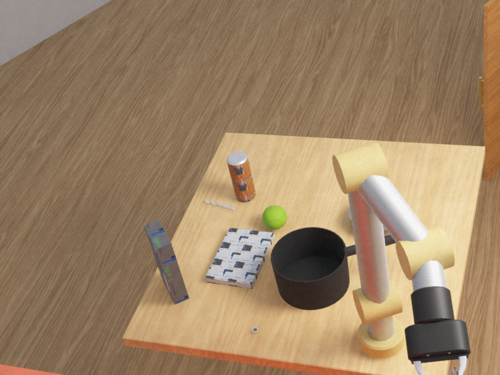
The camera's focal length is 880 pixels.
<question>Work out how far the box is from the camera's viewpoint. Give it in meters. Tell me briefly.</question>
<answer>The camera is 1.95 m from the box.</answer>
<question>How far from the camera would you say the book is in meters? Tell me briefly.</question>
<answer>It's about 2.09 m away.</answer>
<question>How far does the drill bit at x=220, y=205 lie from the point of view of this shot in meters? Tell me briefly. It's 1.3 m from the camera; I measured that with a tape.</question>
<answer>Based on your figure, 1.3 m.</answer>
